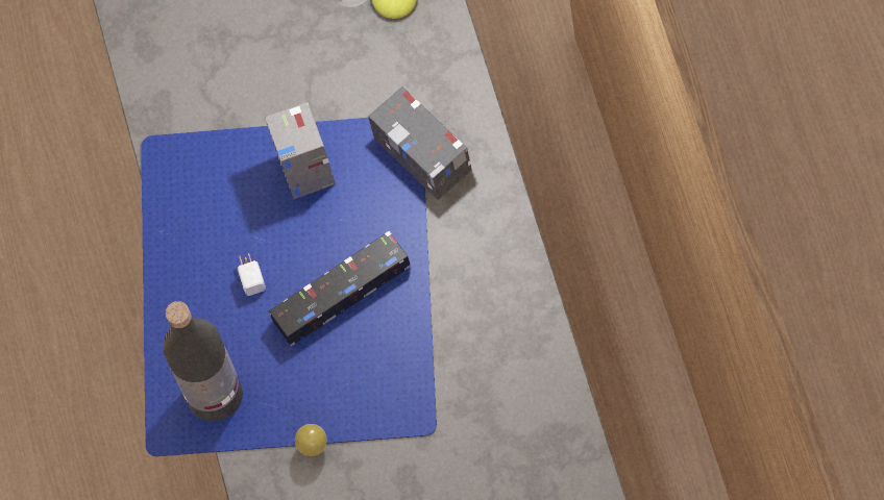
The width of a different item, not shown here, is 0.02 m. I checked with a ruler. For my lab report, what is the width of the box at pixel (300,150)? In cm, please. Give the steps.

Depth ~ 463.8 cm
Edge pixels: (278, 158), (321, 142)
Span in pixels = sqrt((321 - 278)**2 + (158 - 142)**2) = 46 px
Focal length ~ 3480 px
Actual span = depth * span in pixels / focal length = 463.8 * 46 / 3480 = 6.1 cm
